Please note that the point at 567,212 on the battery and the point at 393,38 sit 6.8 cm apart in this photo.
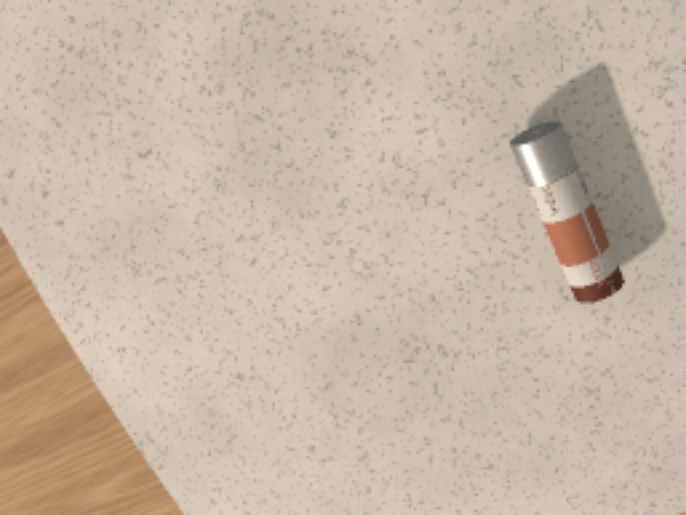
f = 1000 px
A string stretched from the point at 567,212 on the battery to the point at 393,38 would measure 6.8 cm.
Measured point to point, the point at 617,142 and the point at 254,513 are 18 cm apart.
